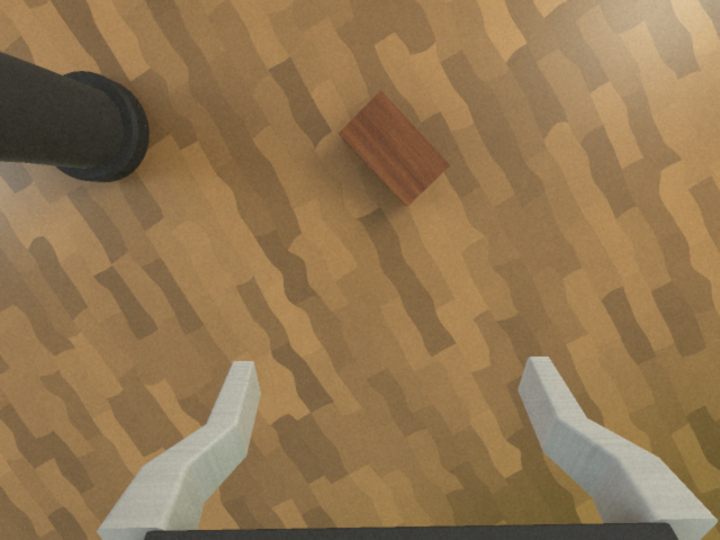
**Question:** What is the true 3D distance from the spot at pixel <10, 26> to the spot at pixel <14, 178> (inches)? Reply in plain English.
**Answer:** It's about 5.1 in.

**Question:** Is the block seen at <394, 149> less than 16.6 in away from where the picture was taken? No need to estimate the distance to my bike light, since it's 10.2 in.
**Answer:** yes

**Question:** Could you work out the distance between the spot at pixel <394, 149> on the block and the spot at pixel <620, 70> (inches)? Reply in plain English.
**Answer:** They're about 7.8 in apart.

